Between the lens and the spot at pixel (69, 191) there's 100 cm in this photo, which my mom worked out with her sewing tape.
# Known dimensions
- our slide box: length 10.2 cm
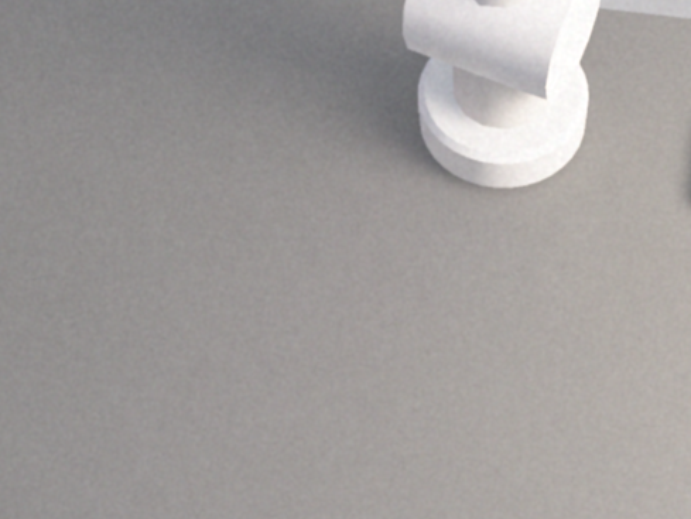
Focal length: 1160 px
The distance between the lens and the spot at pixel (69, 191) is 100 cm.
